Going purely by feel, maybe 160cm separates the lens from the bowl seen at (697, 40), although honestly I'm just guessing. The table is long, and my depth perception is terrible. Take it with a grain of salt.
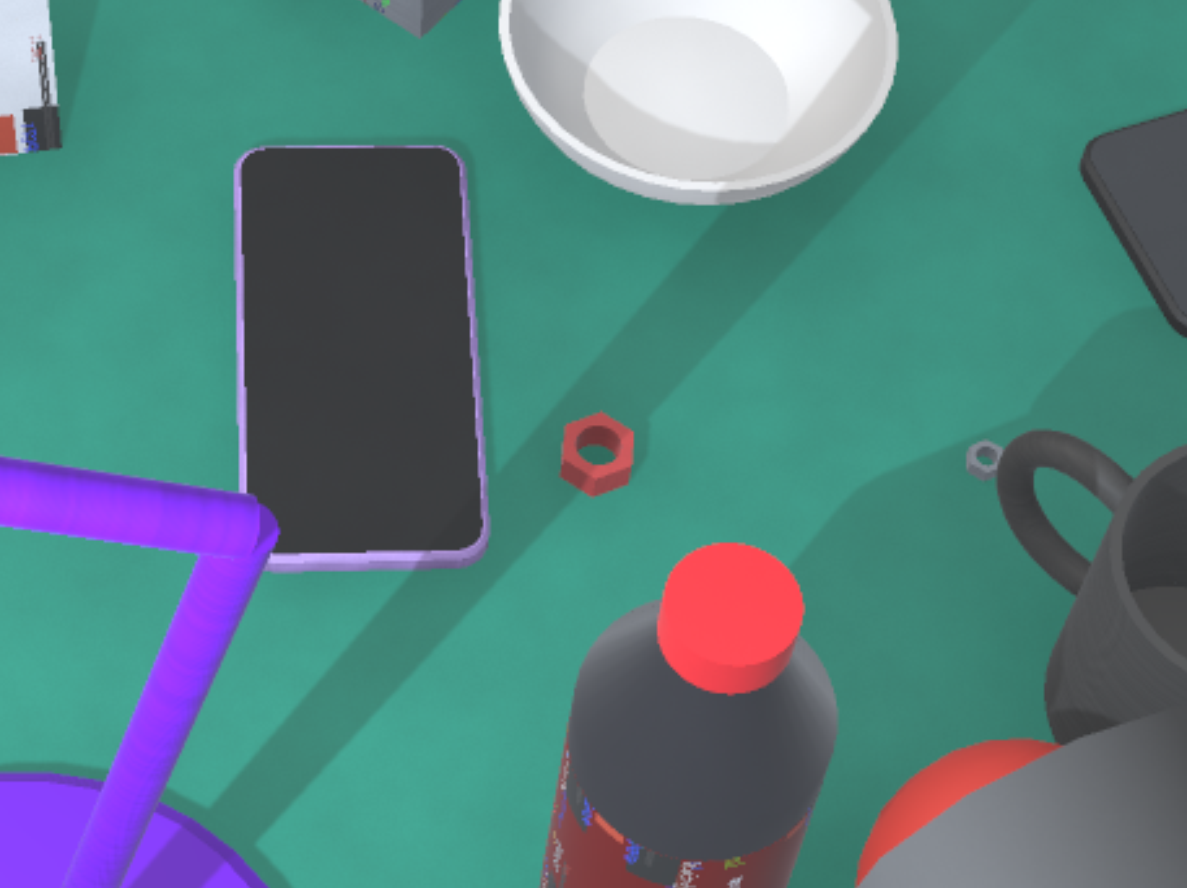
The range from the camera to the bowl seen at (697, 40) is 95cm.
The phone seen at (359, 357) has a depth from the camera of 88cm.
